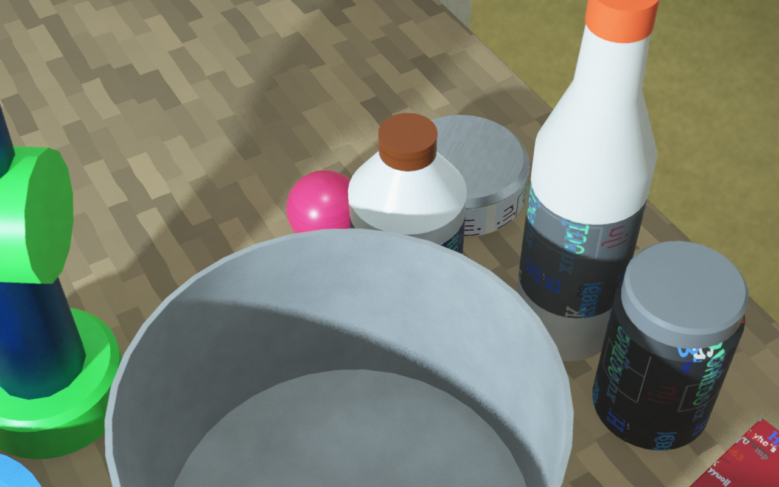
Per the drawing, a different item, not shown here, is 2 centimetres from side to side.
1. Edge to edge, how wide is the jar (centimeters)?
6.1 centimeters
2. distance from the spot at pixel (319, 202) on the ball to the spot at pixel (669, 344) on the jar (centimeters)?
23.1 centimeters
